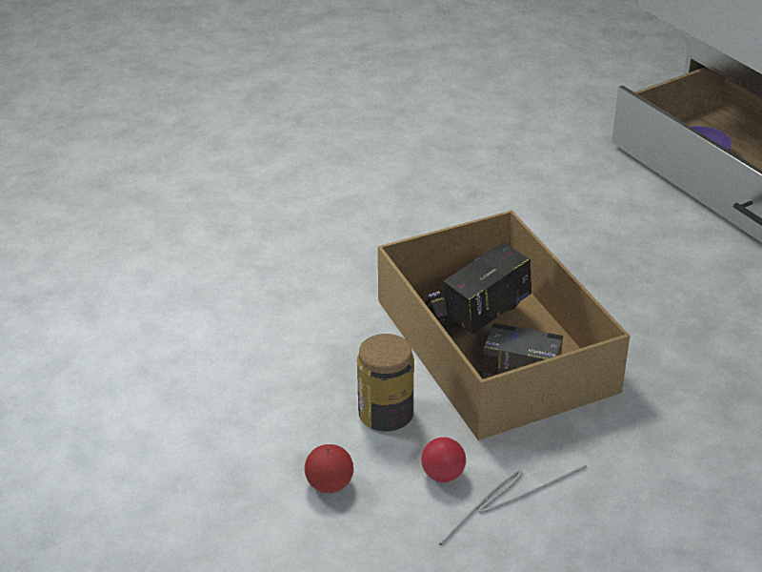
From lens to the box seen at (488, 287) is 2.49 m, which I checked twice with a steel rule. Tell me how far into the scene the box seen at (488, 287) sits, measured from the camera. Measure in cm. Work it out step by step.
Distance ≈ 249.0 cm, as given
There's nothing to calculate: the depth is 249.0 cm.
